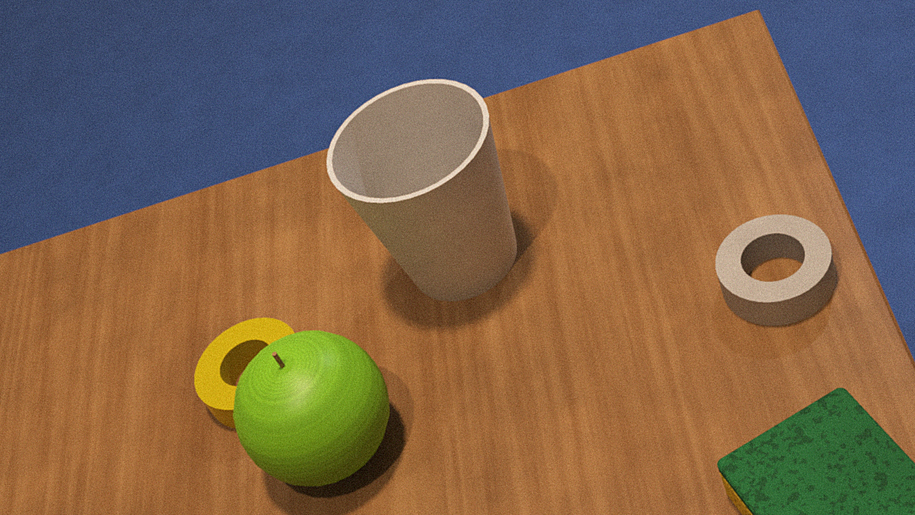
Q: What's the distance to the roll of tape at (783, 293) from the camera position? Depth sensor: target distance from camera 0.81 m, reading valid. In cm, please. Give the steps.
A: Depth ≈ 81.0 cm, as given
There's nothing to calculate: the depth is 81.0 cm.
